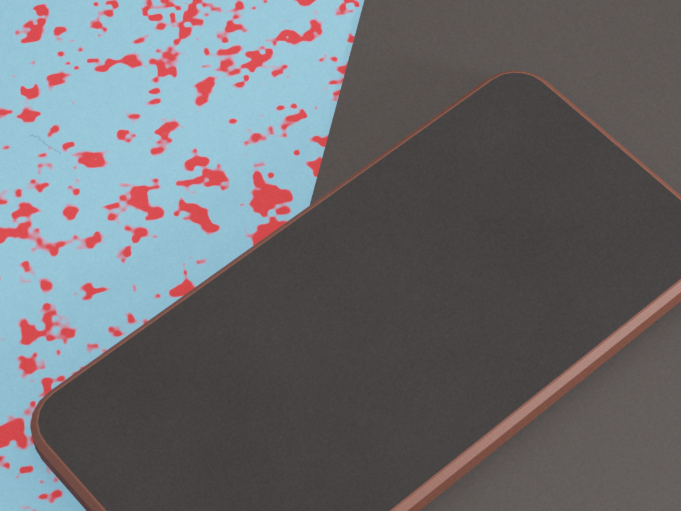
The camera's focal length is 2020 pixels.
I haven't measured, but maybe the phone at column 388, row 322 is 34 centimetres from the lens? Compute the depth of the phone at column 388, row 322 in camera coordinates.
46 centimetres.
